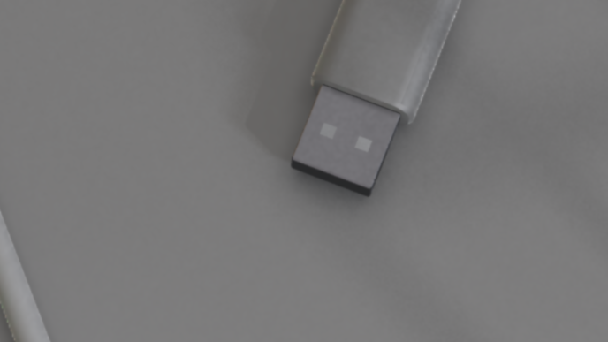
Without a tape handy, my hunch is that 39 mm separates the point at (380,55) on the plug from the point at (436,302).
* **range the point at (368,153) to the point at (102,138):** 38 mm
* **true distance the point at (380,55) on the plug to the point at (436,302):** 36 mm
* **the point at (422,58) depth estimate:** 599 mm
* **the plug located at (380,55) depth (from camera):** 598 mm
